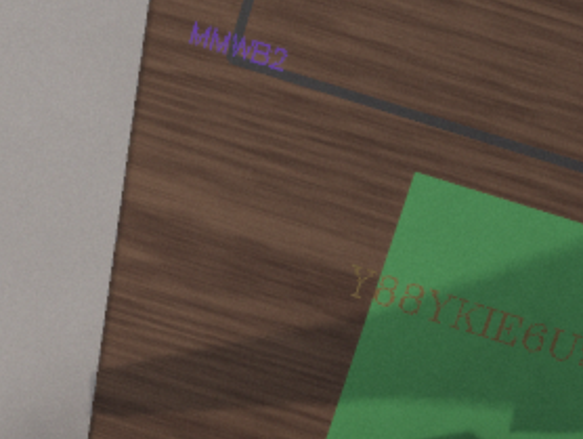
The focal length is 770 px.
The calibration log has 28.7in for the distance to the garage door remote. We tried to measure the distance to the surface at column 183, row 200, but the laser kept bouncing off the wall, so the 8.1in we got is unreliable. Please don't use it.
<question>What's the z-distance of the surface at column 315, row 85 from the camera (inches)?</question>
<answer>6.4</answer>
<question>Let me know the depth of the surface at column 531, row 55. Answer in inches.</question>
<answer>6.4</answer>
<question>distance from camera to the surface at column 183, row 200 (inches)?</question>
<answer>6.4</answer>
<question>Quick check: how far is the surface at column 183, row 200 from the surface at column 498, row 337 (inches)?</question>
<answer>2.9</answer>
